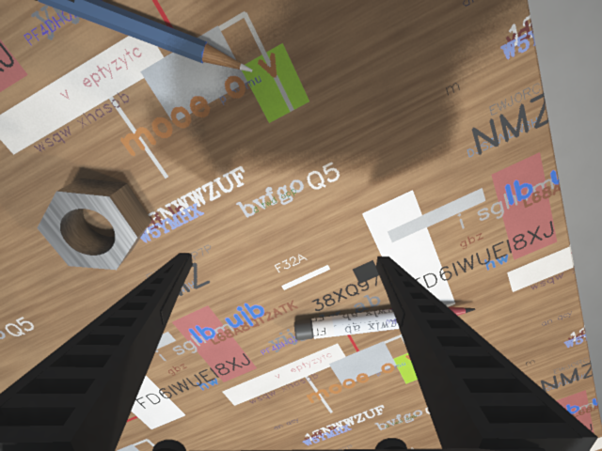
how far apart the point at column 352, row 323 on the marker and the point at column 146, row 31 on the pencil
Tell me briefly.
Looks like 178 mm.
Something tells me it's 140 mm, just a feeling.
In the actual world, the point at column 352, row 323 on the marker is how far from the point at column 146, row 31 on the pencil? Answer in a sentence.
I get 178 mm.
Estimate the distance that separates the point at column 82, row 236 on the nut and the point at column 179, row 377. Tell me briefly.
Just about 115 mm.
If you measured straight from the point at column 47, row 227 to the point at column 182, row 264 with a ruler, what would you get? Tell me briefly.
About 85 mm apart.
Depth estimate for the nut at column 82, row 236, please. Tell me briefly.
Somewhere near 172 mm.
